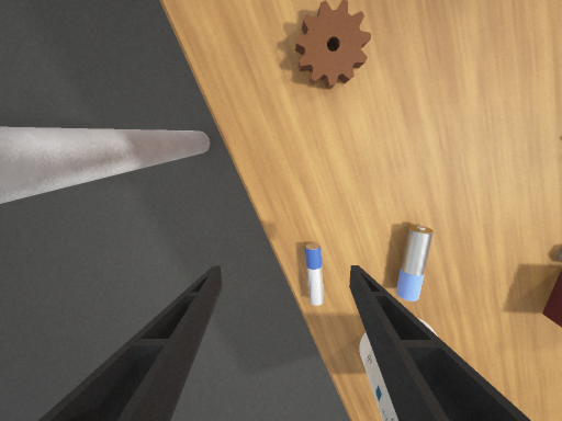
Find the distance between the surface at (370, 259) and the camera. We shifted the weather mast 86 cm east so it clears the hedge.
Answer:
16.8 cm
